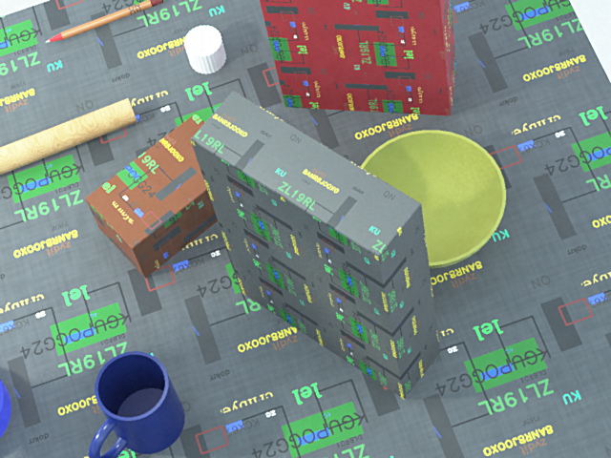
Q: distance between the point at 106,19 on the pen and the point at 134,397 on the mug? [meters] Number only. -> 0.42
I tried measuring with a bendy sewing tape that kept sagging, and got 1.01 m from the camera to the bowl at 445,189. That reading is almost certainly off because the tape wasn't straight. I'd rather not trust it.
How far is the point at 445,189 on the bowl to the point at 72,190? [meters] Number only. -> 0.36
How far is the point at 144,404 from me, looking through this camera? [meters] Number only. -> 1.63
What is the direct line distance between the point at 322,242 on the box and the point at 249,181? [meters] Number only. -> 0.07
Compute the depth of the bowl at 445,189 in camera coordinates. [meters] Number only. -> 1.69
